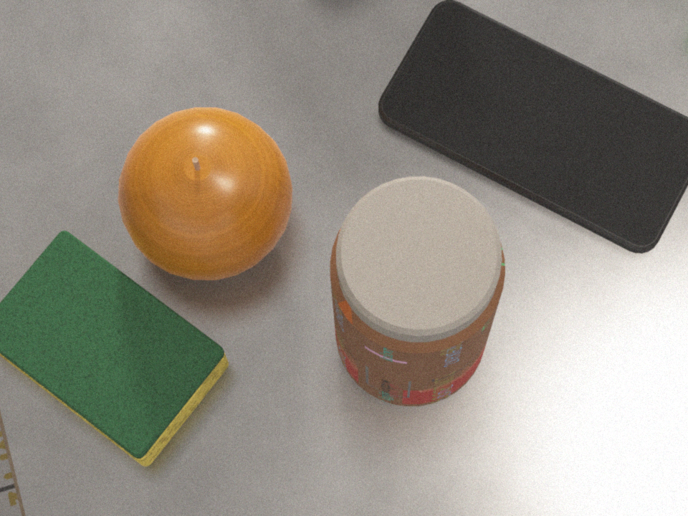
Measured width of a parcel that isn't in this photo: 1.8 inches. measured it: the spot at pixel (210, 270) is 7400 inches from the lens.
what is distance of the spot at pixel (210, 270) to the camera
Roughly 28 inches. The 7400 inches figure must have the wrong number or unit.
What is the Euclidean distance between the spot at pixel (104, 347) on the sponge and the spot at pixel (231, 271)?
2.6 inches
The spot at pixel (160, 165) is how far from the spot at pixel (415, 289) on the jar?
5.7 inches
